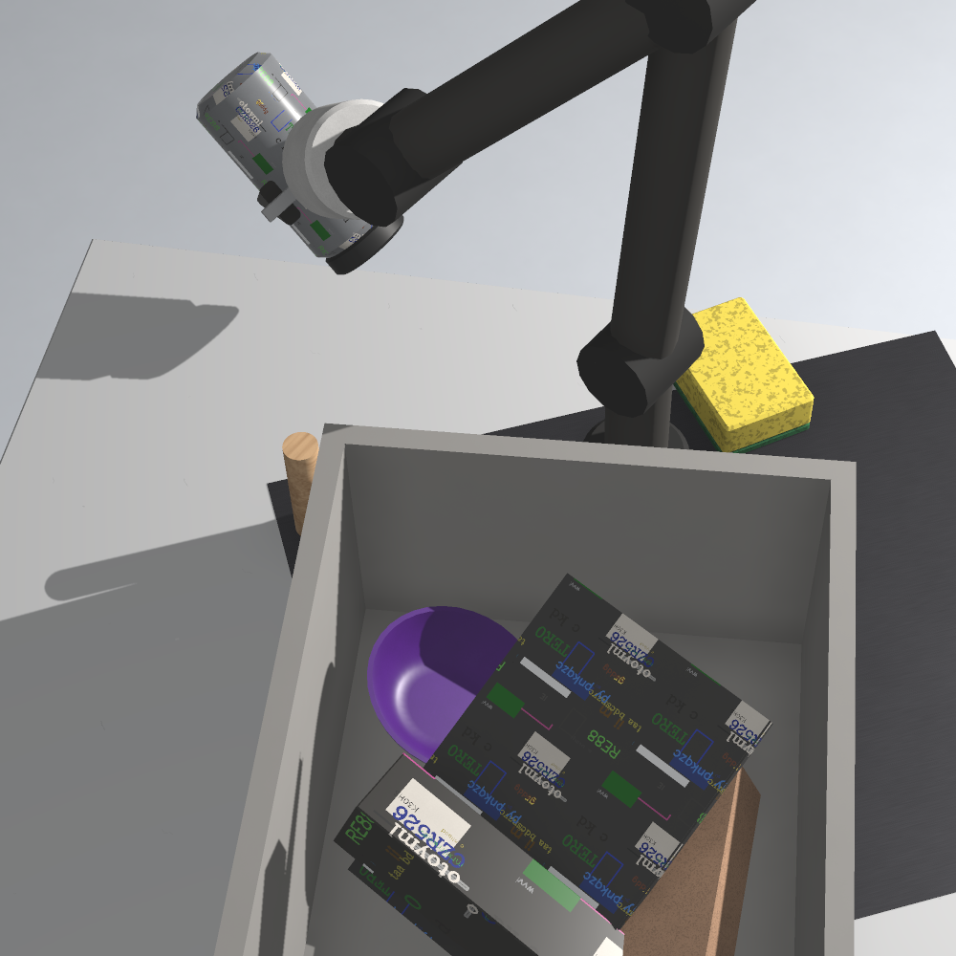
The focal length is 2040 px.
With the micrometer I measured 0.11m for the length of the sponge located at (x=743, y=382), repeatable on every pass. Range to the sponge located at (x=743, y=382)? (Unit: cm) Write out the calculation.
Real size ≈ 11.0 cm (from the question)
Opposite edges: (692, 314), (776, 439)
Size in pixels = √((776 − 692)² + (439 − 314)²) = 151 px
Depth = focal length × real size / size in pixels = 2040 × 11.0 / 151 = 148.6 cm
